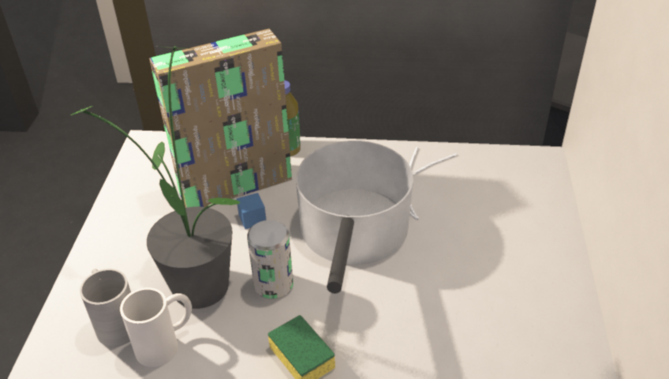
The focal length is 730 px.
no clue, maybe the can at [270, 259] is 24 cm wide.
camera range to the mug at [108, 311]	107 cm
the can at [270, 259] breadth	6.4 cm
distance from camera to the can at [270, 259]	112.2 cm
